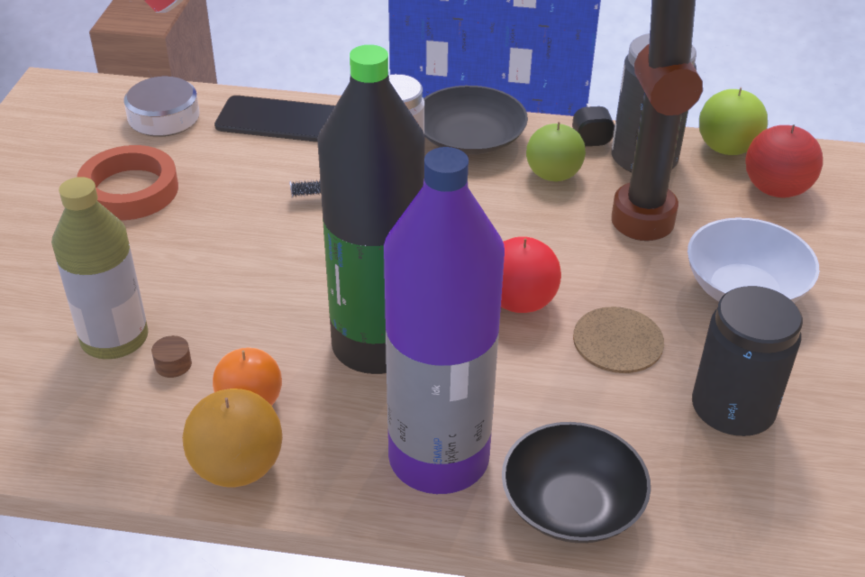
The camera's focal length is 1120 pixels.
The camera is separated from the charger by 129.3 centimetres.
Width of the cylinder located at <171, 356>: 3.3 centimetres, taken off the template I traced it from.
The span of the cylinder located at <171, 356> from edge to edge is 3.3 centimetres.
